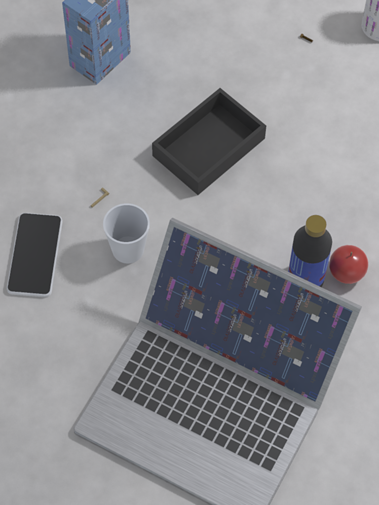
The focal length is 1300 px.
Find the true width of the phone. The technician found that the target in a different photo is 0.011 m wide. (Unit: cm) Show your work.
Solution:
Distance ~ 202.6 cm
Edge pixels: (13, 251), (56, 258)
Size in the image = sqrt((56 - 13)**2 + (258 - 251)**2) = 44 px
True size = distance * size in the image / focal length = 202.6 * 44 / 1300 = 6.9 cm
